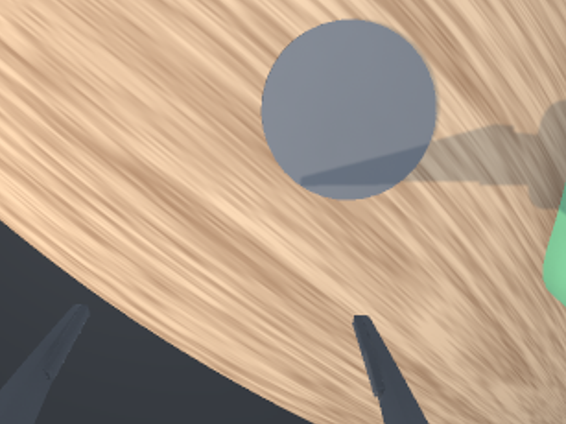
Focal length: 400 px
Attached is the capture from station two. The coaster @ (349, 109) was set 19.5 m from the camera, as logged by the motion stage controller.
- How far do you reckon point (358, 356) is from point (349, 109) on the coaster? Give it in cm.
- 16.8 centimetres.
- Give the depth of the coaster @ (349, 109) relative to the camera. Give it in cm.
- About 19.5 centimetres, going by the photo. Is 19.5 m a typo?
